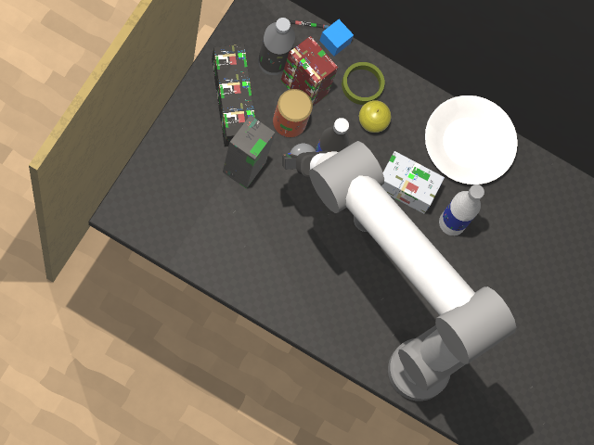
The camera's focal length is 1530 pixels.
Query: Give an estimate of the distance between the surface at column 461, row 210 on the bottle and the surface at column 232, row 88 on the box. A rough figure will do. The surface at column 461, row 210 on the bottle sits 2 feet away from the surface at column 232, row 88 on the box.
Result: 2 feet
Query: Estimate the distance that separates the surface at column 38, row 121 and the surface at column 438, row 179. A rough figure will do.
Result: Approximately 5 feet
